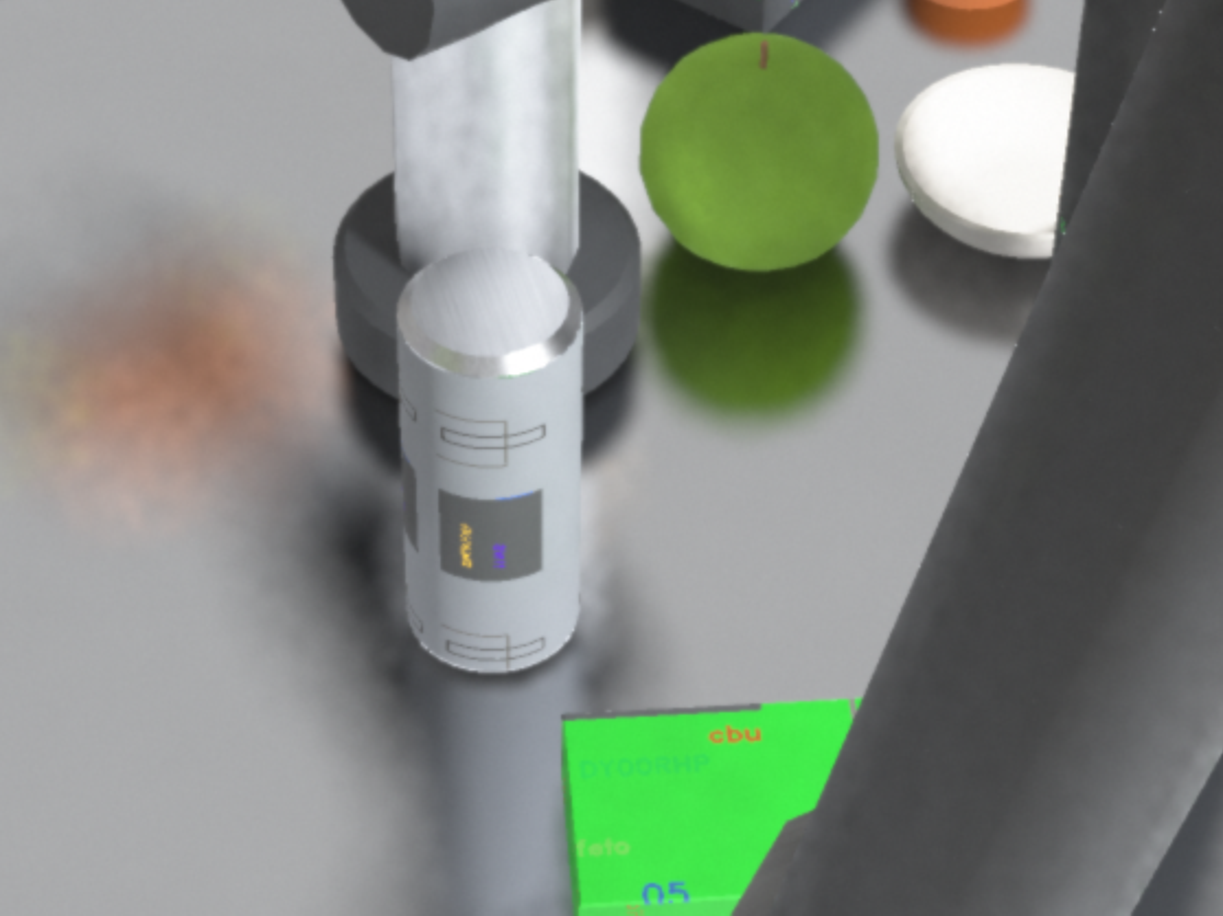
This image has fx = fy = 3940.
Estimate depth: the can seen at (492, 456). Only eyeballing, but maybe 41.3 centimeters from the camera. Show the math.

Actual size: about 5.2 cm
Endpoints: (402, 460), (579, 460)
Apparent size = 579 - 402 = 177 px
Distance from the camera = focal length * actual size / apparent size = 3940 * 5.2 / 177 = 115.8 cm
